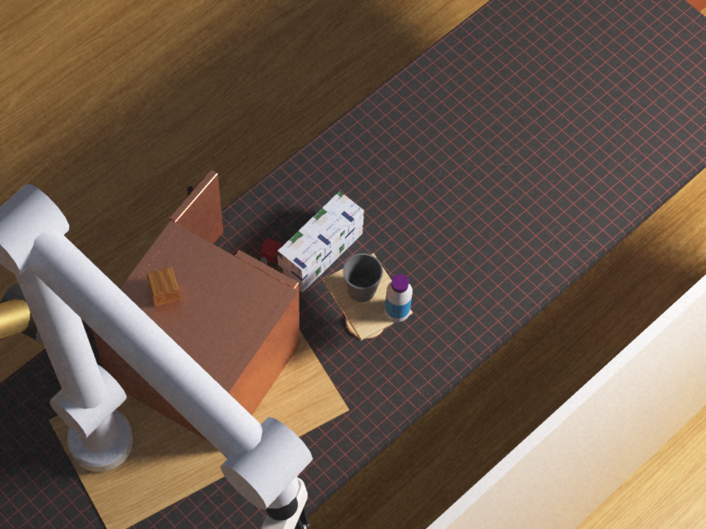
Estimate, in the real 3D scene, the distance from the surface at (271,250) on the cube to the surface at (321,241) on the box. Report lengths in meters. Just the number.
0.11

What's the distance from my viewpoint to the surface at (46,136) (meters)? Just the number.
4.18

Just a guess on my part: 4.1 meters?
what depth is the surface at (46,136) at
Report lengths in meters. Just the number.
4.18

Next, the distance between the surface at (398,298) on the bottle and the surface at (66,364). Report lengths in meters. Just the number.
0.61

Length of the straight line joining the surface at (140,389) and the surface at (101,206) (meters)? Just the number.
1.15

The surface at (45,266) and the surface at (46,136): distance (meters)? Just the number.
1.88

